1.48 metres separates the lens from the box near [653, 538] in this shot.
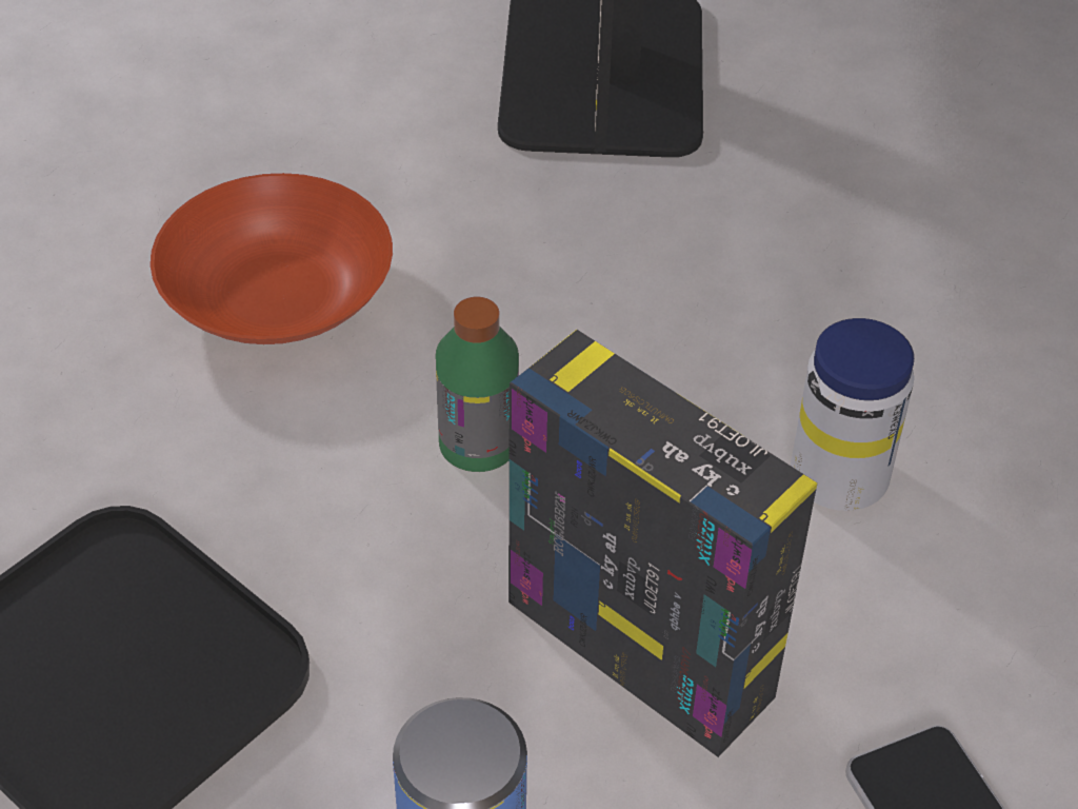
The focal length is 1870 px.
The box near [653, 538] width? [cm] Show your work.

Distance = 148.0 cm, as given
Opposite edges: (510, 455), (787, 632)
Size in pixels = sqrt((787 - 510)^2 + (632 - 455)^2) = 329 px
Actual size = distance * size in pixels / focal length = 148.0 * 329 / 1870 = 26.0 cm
